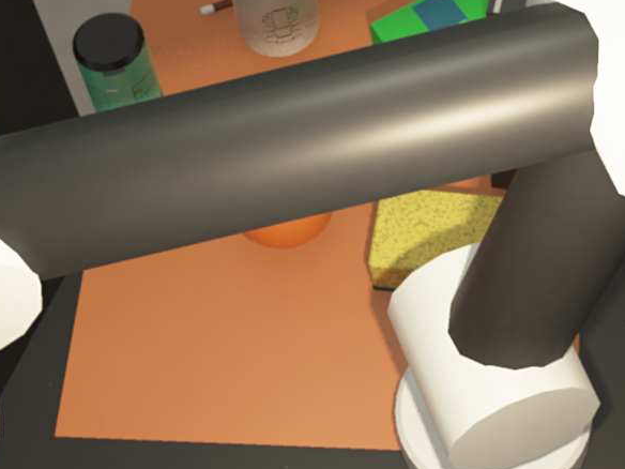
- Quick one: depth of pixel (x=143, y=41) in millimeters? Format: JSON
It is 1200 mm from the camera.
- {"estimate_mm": 1200}
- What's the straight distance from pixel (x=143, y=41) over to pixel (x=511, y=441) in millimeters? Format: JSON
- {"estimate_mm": 386}
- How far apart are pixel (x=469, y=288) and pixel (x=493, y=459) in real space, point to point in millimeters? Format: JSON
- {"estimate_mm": 130}
